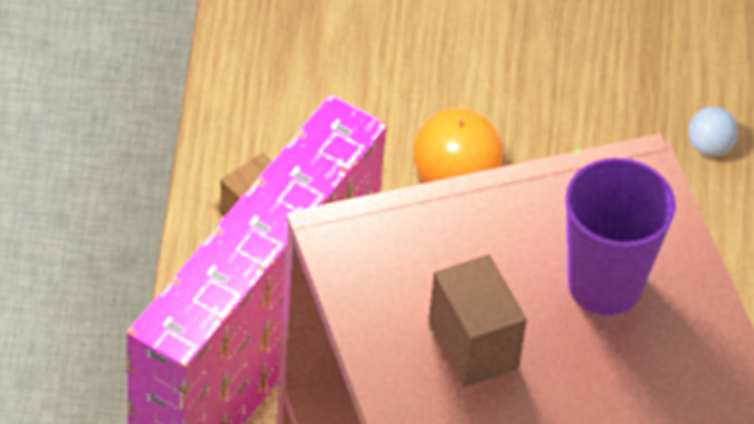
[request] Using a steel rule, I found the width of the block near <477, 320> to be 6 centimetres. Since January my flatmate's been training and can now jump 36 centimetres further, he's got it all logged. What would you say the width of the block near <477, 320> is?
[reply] 6 centimetres
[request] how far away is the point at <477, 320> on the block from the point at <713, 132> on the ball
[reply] 71 centimetres
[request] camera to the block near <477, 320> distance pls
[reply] 220 centimetres
